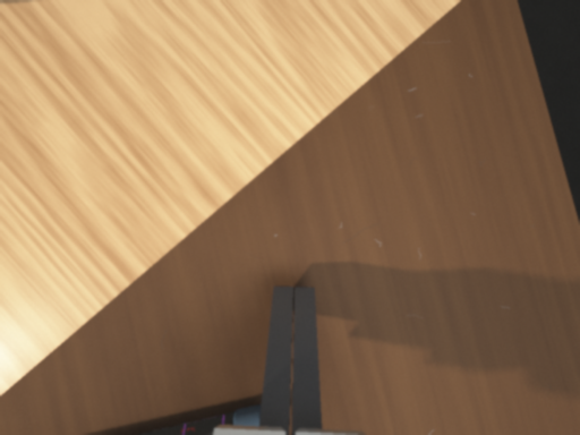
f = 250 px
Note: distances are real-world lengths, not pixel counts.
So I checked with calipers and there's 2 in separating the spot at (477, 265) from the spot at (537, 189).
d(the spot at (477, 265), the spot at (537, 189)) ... 2 in
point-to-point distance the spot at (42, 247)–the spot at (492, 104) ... 9 in
